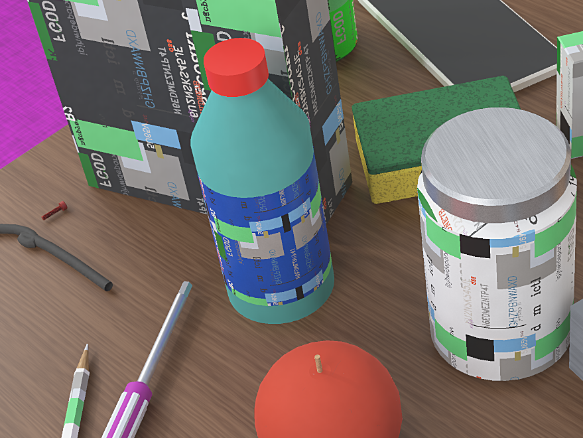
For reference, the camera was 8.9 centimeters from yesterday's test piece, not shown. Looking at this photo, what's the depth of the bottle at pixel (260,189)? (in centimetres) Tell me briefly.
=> About 63 centimeters.
